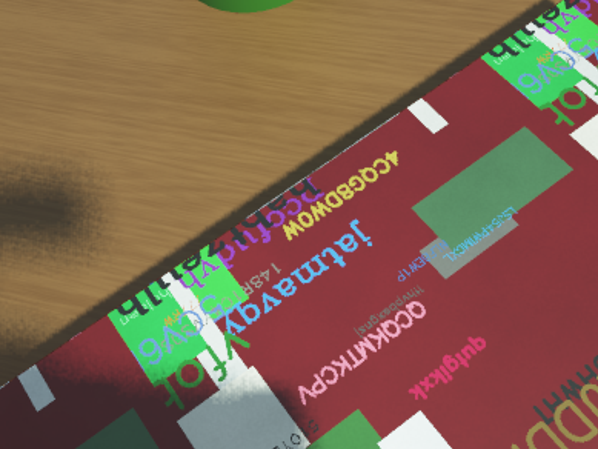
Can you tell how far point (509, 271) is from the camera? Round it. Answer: Measured from the camera, point (509, 271) is 22 cm away.
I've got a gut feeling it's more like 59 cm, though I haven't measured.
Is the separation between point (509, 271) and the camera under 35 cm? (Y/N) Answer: Y.
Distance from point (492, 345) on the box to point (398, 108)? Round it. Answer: The straight-line distance between point (492, 345) on the box and point (398, 108) is 10 cm.
